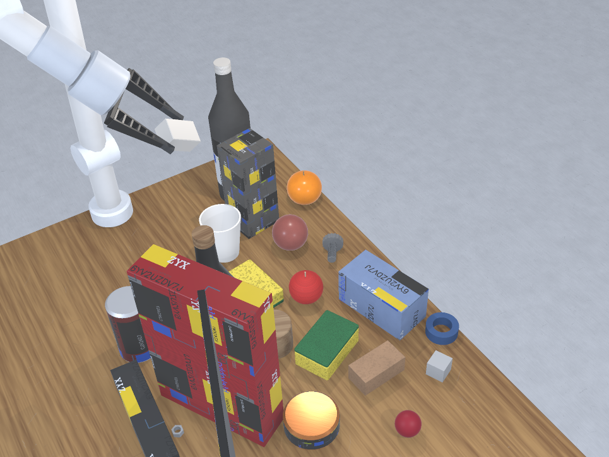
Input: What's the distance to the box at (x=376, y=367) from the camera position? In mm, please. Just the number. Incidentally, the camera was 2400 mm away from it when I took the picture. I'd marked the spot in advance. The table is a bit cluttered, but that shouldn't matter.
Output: 2400
